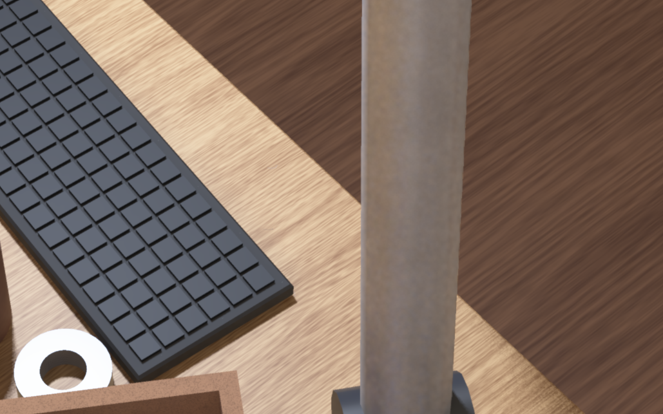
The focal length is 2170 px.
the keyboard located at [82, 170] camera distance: 1562 mm.
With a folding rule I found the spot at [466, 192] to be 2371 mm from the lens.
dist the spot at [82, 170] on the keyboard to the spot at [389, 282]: 398 mm.
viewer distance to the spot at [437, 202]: 1090 mm.
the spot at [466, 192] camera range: 2371 mm.
